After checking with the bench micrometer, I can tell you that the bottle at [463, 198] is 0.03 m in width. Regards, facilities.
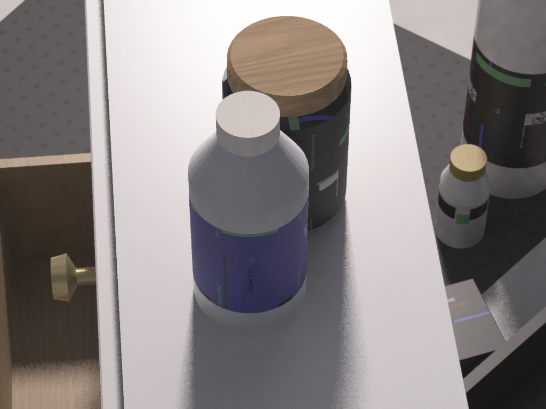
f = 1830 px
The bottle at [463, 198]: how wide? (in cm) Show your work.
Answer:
True size ≈ 3.0 cm (from the question)
So the width is 3.0 cm.
